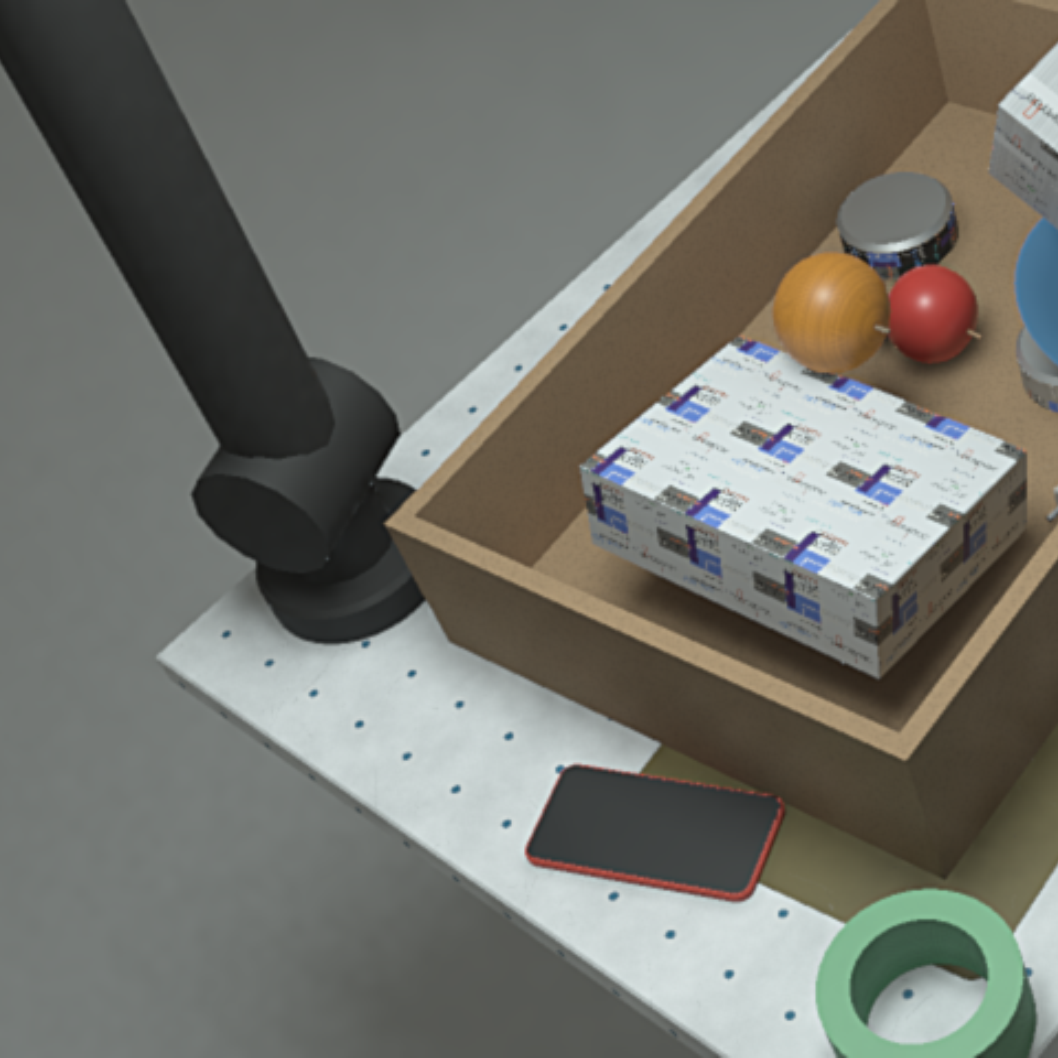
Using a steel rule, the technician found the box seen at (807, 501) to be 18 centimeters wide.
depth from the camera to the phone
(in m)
Approx. 1.08 m

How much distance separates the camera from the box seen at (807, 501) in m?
Approx. 1.08 m

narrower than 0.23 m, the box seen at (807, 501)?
Yes

